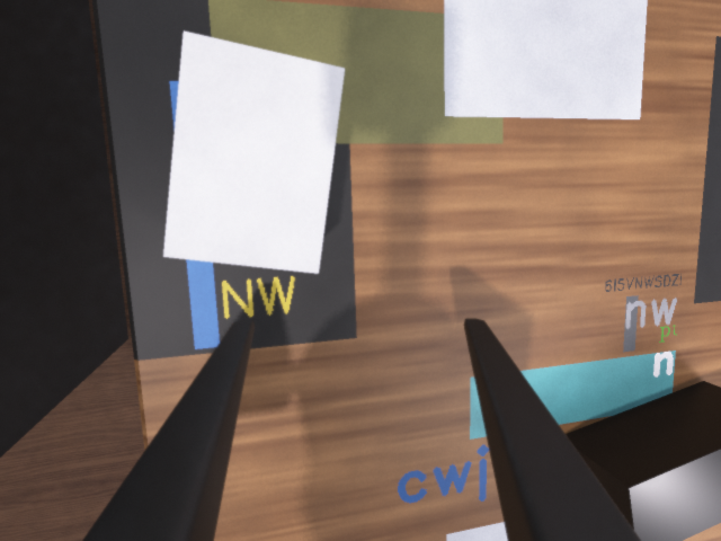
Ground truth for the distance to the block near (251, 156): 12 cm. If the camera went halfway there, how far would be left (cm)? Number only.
6
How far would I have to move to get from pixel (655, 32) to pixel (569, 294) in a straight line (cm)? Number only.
13.7
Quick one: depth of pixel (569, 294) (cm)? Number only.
21.6
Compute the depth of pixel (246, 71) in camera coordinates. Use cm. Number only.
11.7
